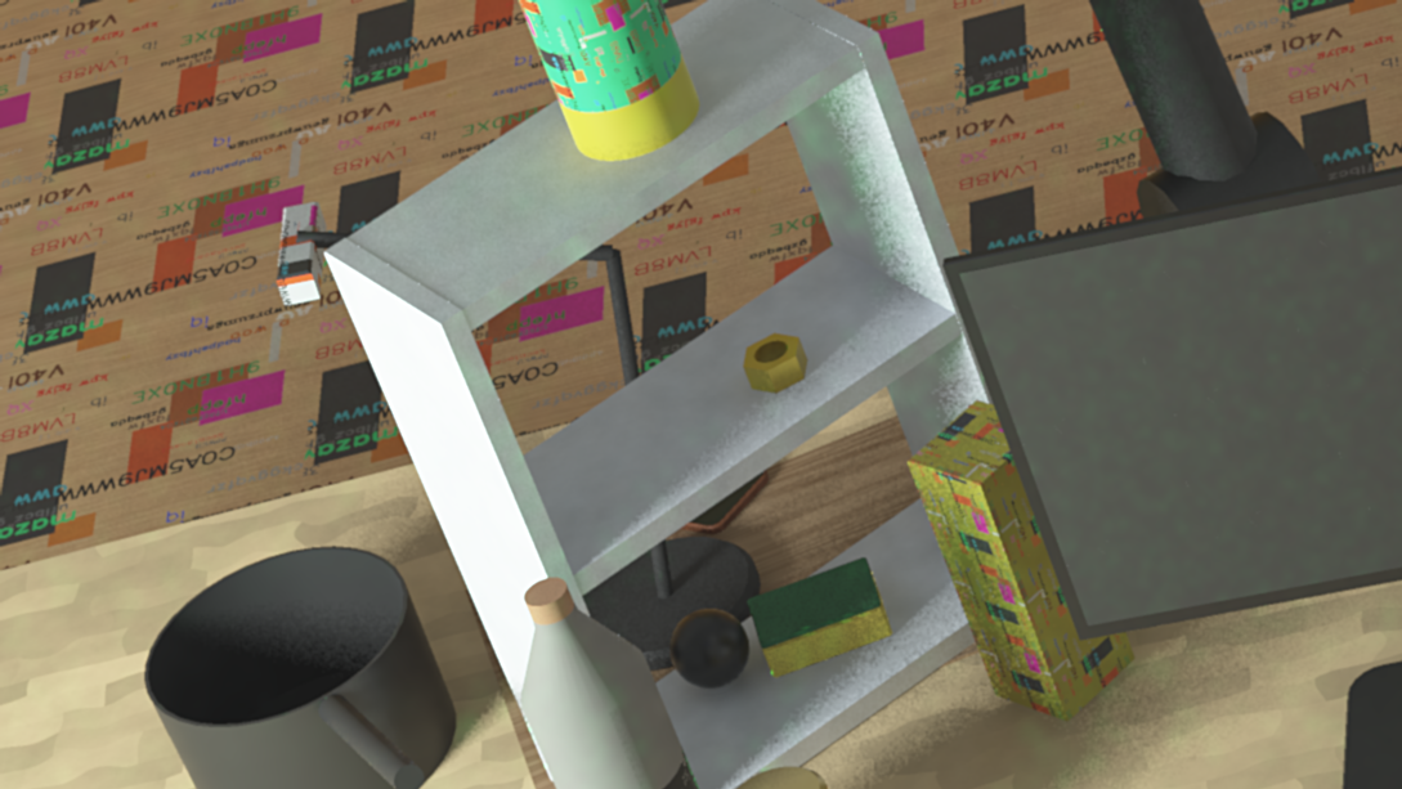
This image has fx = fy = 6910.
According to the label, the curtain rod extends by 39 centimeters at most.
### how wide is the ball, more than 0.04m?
Yep.

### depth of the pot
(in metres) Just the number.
5.07

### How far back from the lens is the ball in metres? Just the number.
4.86

